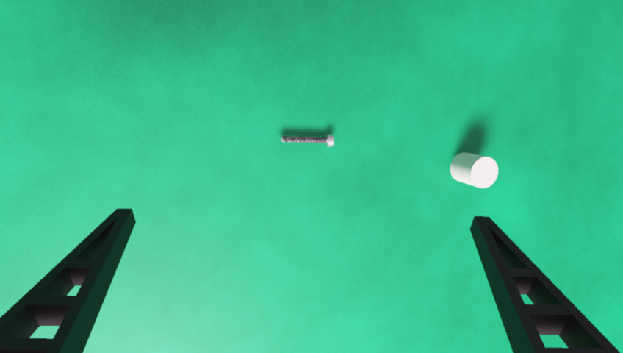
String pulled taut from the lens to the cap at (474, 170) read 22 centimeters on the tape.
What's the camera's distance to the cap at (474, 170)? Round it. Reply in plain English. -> 22 centimeters.
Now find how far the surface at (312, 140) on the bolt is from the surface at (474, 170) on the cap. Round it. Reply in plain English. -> I get 8 centimeters.
